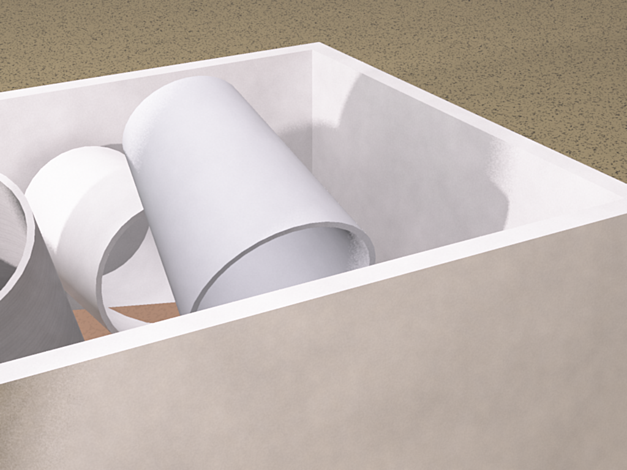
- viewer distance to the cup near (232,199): 49.3 cm.
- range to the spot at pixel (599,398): 55.3 cm.
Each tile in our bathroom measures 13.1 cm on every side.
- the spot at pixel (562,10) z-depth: 172.3 cm.
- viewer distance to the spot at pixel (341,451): 47.9 cm.
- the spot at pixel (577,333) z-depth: 52.8 cm.
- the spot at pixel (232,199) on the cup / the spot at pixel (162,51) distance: 107.1 cm.
